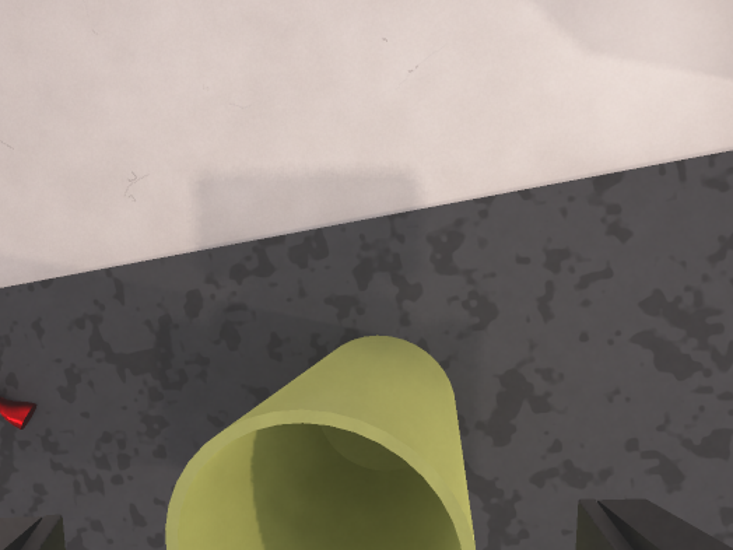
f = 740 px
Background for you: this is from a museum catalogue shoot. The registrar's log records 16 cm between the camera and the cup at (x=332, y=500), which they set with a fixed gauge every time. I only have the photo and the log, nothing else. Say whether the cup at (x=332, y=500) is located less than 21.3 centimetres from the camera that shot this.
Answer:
yes
